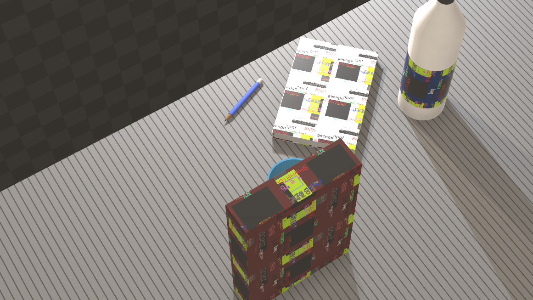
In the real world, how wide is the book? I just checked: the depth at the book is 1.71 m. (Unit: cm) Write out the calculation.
Depth = 171.0 cm (from the question)
Edge pixels: (286, 85), (365, 105)
Span in pixels = sqrt((365 - 286)**2 + (105 - 85)**2) = 81 px
Focal length ~ 920 px
Actual span = depth * span in pixels / focal length = 171.0 * 81 / 920 = 15.1 cm
